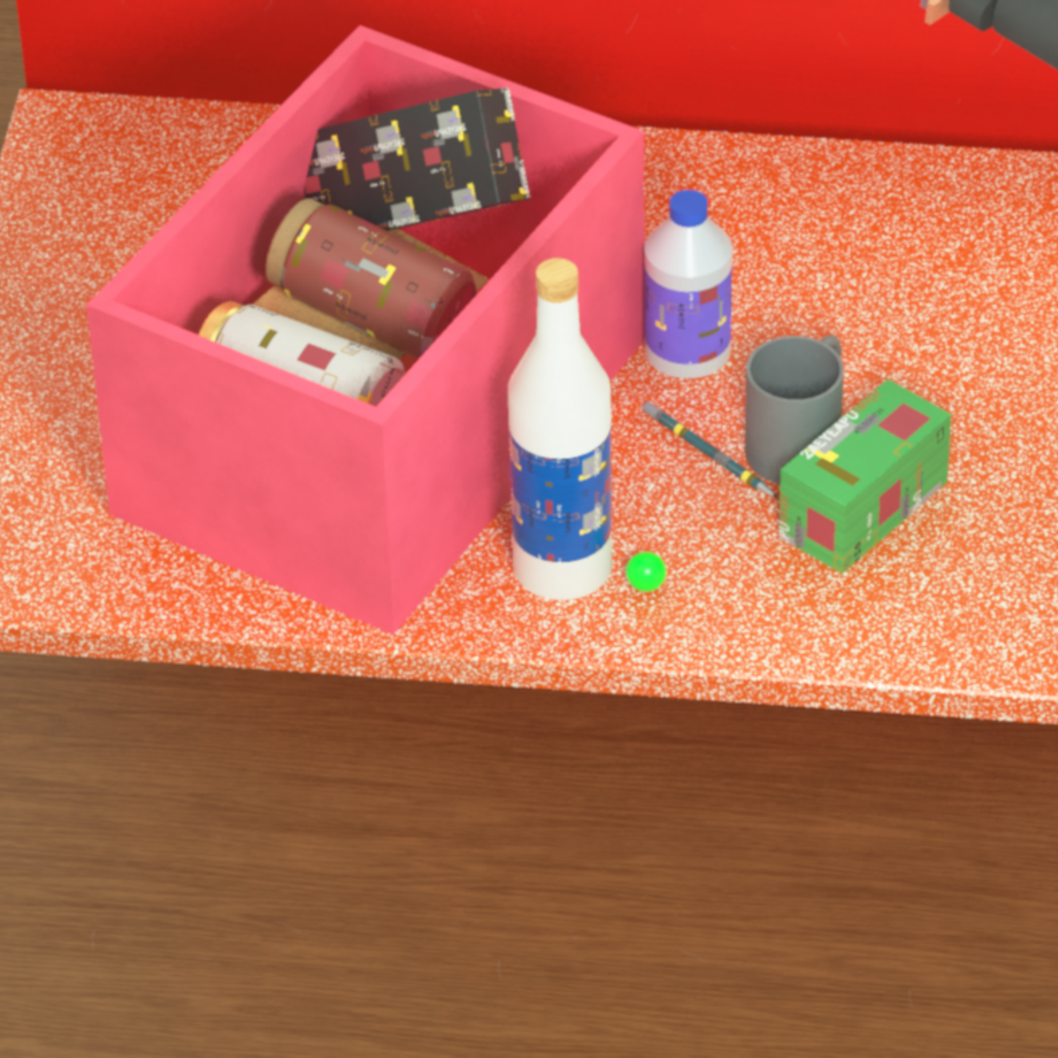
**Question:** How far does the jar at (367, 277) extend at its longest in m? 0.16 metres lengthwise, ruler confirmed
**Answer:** 0.16

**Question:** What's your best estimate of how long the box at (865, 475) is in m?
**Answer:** 0.16

